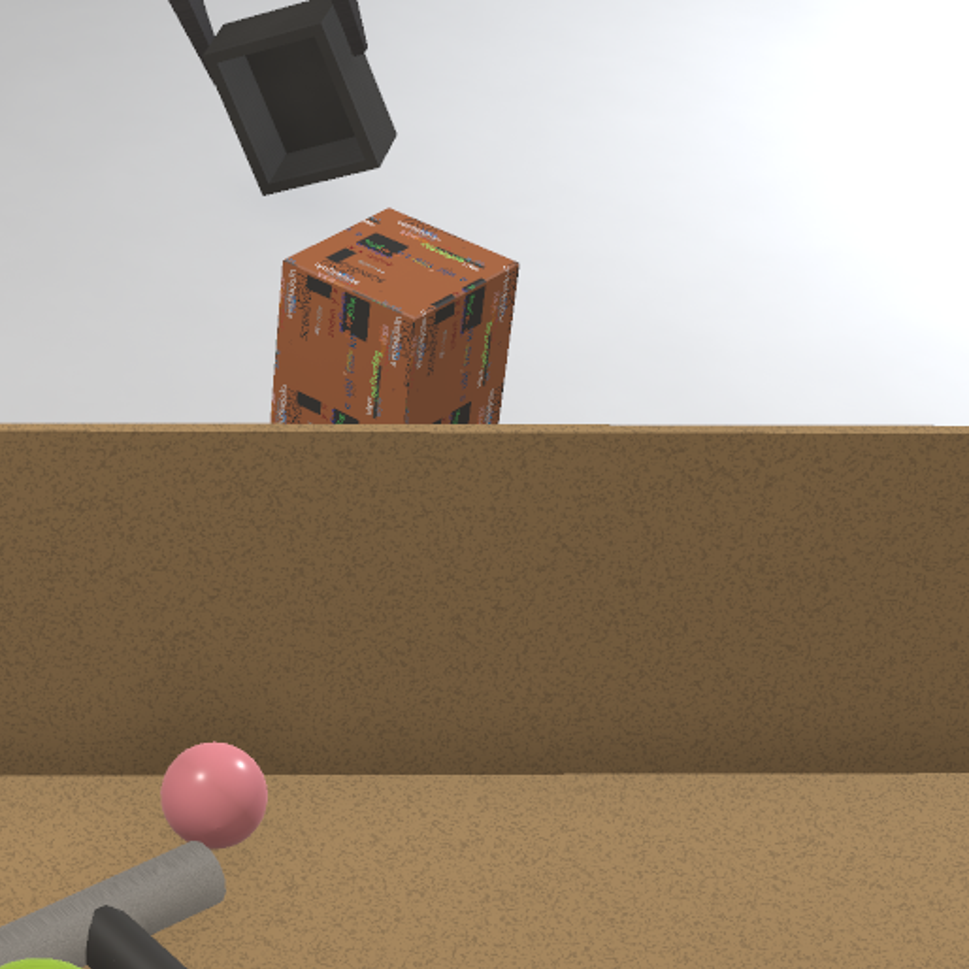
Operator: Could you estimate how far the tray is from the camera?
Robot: Approximately 63.6in.
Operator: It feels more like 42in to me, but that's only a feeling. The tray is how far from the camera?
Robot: Approximately 63.6in.
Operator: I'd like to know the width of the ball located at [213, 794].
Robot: Approximately 1.6in.
